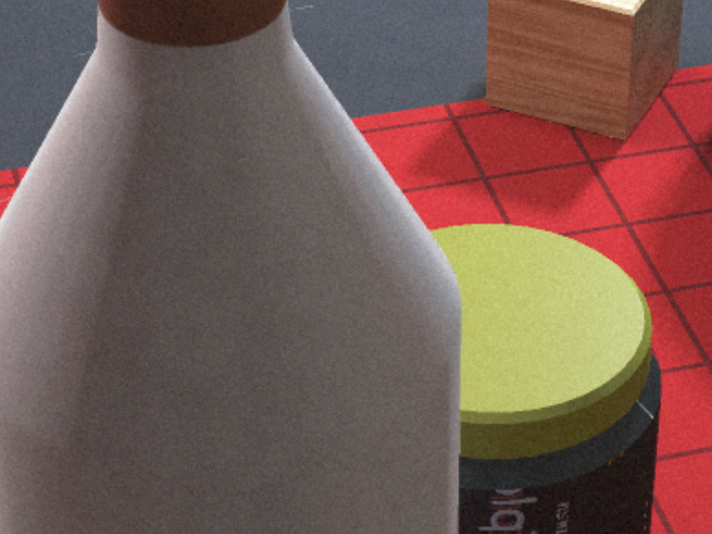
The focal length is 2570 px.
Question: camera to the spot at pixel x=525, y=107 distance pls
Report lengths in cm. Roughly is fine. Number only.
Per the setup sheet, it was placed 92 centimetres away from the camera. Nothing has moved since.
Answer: 92

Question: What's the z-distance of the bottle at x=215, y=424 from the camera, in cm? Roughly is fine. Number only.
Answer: 42

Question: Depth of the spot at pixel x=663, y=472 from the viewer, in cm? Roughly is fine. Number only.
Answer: 77

